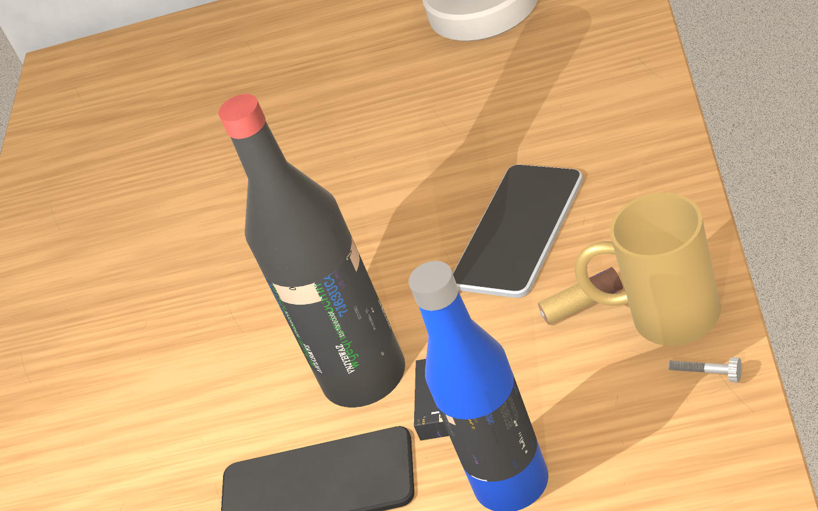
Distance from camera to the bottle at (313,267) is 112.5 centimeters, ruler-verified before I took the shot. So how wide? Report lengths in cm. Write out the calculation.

Depth ≈ 112.5 cm (given)
Opposite edges: (262, 270), (347, 228)
Span in the image = √((347 - 262)² + (270 - 228)²) = 95 px
Focal length ≈ 1480 px
Physical span = depth × span in the image / focal length = 112.5 × 95 / 1480 = 7.2 cm
